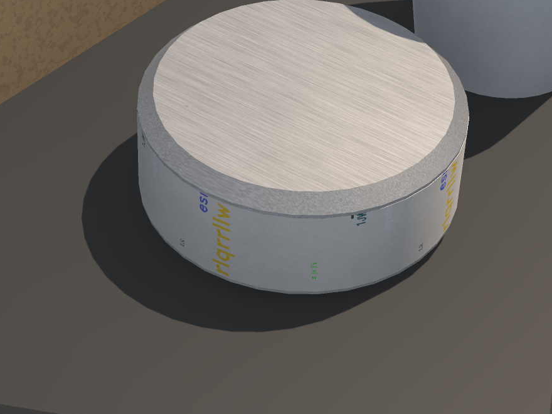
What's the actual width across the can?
3.2 in
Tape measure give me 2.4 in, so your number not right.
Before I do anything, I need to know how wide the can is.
2.4 in
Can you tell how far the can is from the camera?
12.8 in
